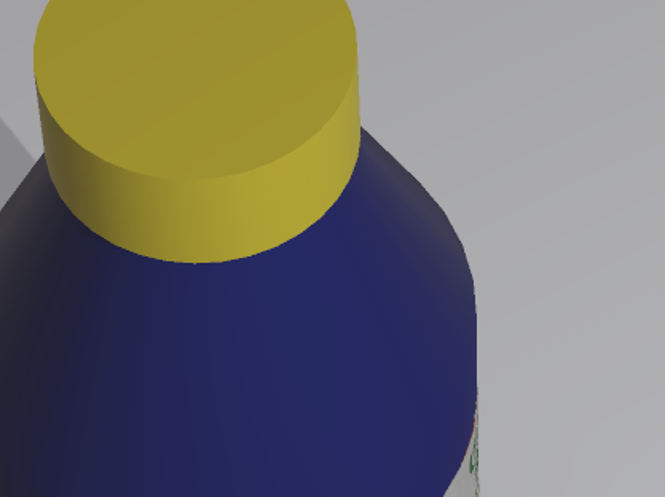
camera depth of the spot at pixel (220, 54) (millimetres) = 445
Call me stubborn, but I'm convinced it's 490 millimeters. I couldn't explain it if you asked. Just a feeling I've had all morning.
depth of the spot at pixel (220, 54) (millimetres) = 445
